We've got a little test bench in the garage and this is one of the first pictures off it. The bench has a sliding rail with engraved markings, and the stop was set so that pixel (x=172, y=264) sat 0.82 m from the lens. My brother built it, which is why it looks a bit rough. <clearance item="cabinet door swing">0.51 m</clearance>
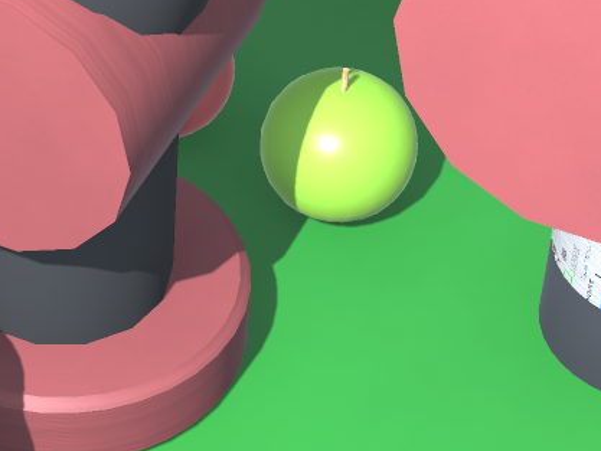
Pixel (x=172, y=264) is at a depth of 0.82 m.
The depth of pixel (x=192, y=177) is 0.893 m.
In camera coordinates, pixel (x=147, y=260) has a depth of 0.791 m.
